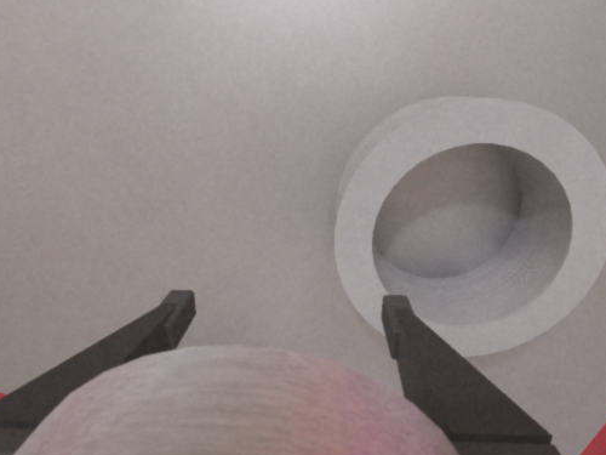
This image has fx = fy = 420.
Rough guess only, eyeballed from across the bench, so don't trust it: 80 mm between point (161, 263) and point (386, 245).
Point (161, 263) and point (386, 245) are 121 mm apart.
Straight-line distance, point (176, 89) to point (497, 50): 145 mm.
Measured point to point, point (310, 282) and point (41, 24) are 174 mm apart.
